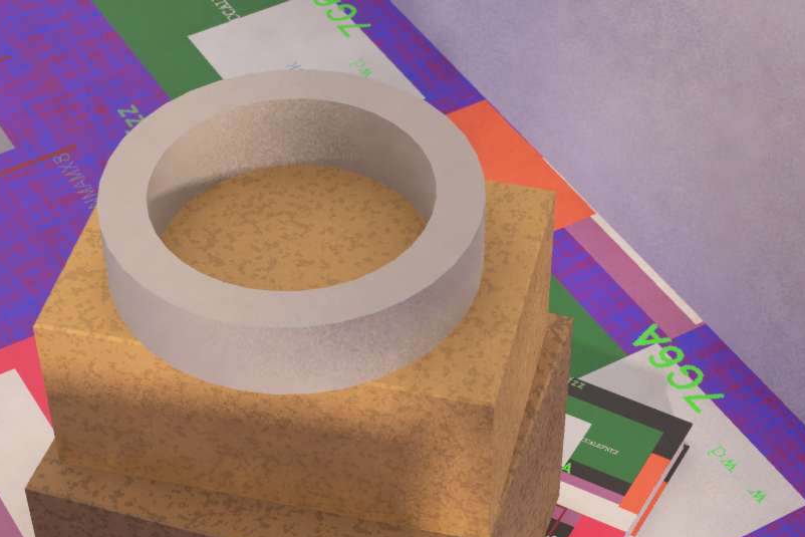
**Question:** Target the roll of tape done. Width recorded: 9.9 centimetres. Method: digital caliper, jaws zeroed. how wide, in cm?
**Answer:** 9.9 cm

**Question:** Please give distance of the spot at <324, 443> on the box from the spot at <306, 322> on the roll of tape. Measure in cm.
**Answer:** roughly 5.1 cm

